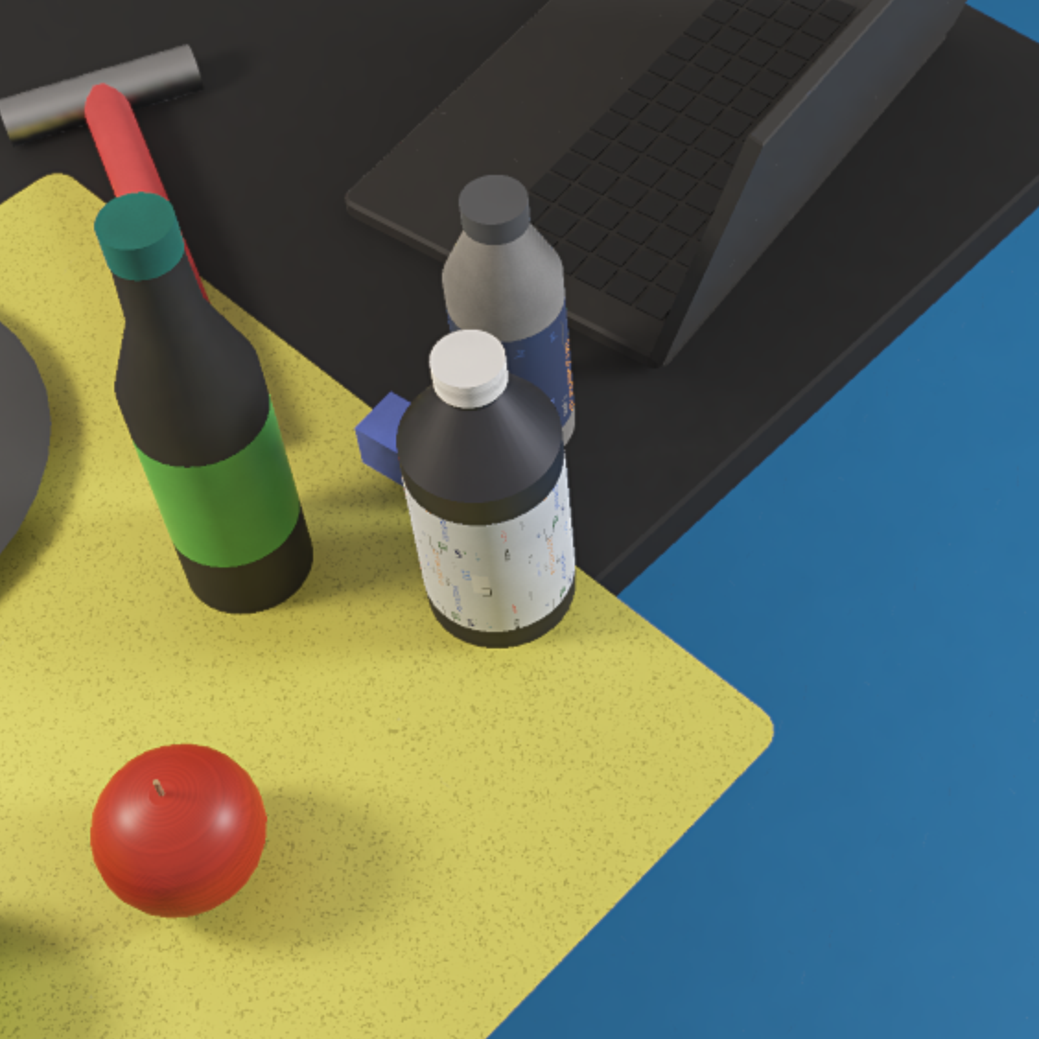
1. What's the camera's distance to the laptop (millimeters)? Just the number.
1064
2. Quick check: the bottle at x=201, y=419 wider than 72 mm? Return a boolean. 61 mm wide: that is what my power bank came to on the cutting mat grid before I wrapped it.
False
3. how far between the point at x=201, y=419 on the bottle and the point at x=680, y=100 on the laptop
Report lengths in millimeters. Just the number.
401
